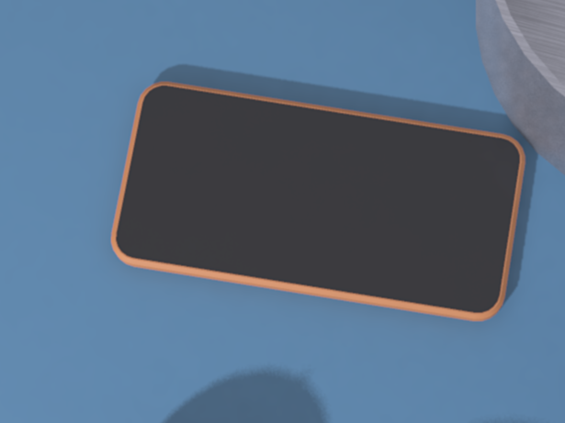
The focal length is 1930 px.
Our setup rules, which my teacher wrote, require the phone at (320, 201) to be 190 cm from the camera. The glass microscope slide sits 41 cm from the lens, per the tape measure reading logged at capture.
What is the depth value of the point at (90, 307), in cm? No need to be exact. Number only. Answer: 74
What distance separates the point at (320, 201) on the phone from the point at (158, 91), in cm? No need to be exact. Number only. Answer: 8
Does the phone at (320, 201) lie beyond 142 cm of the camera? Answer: no
